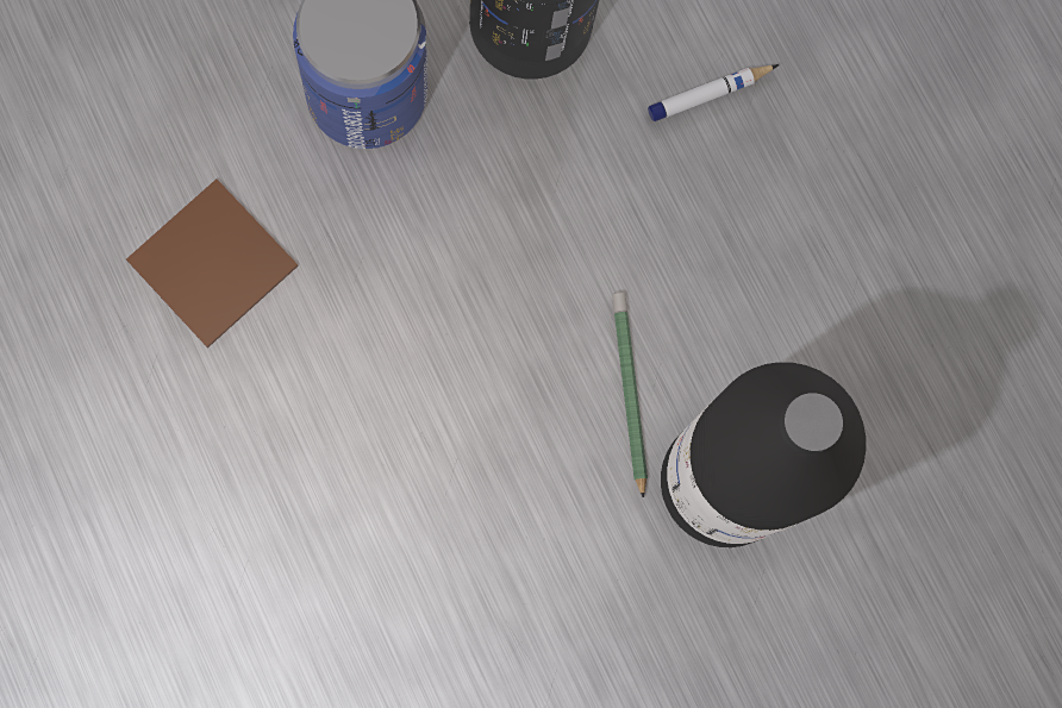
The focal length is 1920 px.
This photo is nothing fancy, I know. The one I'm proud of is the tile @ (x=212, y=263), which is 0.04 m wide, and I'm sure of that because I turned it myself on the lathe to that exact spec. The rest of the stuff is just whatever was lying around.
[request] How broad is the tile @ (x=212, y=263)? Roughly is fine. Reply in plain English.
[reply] 0.04 m wide.
